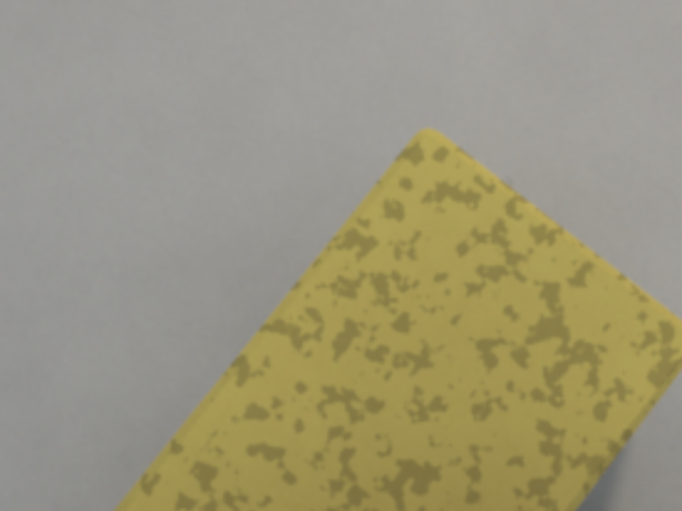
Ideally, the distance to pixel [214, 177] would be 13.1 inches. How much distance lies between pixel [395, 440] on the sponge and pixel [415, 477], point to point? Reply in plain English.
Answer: Approximately 0.3 inches.
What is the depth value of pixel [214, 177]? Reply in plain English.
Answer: Roughly 10.9 inches.
